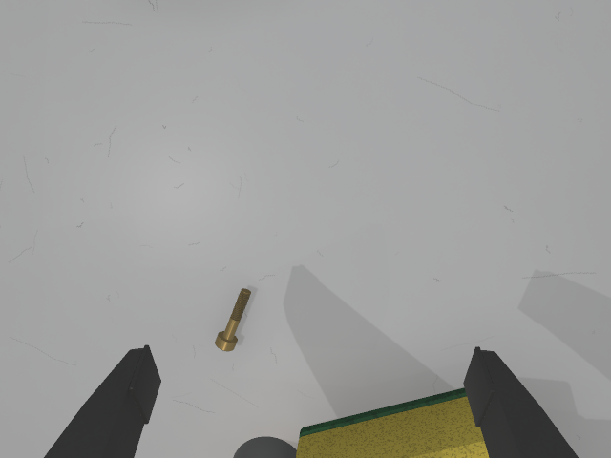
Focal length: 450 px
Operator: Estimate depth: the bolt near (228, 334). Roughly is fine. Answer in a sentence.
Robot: The camera sees the bolt near (228, 334) at a depth of 20 cm.
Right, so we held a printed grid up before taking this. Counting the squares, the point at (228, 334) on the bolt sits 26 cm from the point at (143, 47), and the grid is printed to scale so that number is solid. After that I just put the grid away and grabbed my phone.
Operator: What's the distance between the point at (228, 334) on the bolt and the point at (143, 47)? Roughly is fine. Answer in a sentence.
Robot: Going straight from the point at (228, 334) on the bolt to the point at (143, 47) covers 26 cm.
